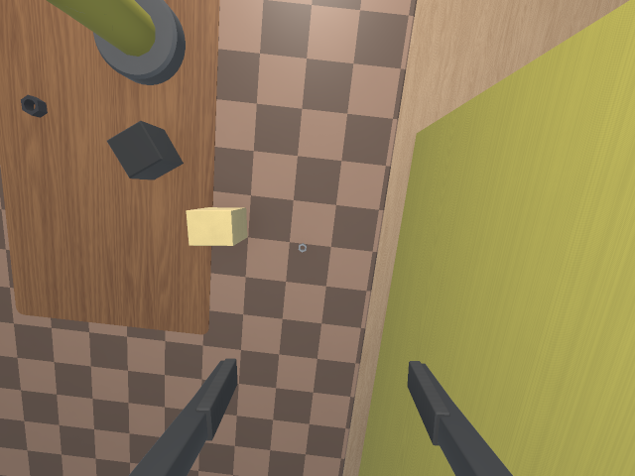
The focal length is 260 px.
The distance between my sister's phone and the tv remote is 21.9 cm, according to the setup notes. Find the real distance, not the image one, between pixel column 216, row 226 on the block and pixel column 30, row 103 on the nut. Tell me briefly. They're about 27.2 cm apart.
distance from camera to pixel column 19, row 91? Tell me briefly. Roughly 30.6 cm from the viewpoint.
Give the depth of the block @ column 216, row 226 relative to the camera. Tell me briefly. Roughly 27.3 cm from the viewpoint.
